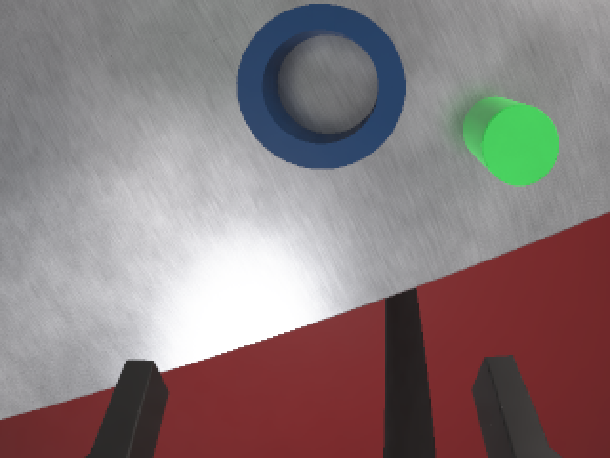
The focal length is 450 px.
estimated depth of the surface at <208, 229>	38cm.
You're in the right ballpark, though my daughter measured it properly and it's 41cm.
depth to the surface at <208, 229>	41cm.
